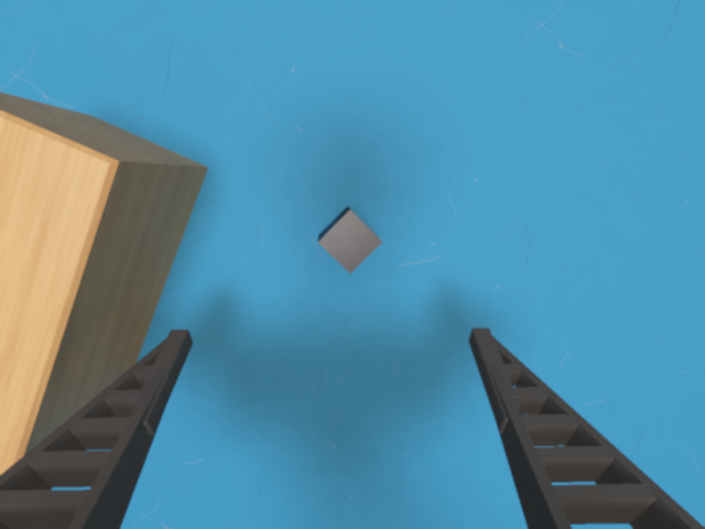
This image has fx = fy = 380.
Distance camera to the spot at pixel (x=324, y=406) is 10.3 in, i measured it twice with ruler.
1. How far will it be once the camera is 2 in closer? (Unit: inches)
It works out to 8.3 in.
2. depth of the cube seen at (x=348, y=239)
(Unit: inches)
8.3 in from the camera.
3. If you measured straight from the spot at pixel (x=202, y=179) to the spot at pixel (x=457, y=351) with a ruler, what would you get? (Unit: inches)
Straight line: 7.7 in.
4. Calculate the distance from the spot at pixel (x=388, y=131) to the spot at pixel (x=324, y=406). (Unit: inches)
7.2 in
